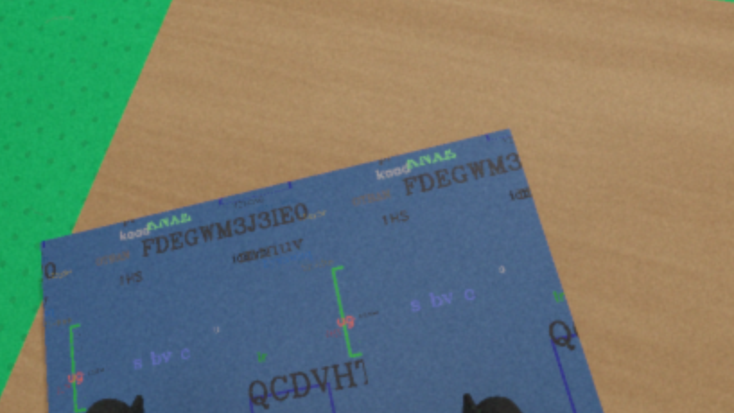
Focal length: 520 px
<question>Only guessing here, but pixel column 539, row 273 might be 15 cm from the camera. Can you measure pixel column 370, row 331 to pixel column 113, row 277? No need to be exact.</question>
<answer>8 cm</answer>
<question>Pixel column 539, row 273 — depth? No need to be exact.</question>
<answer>14 cm</answer>
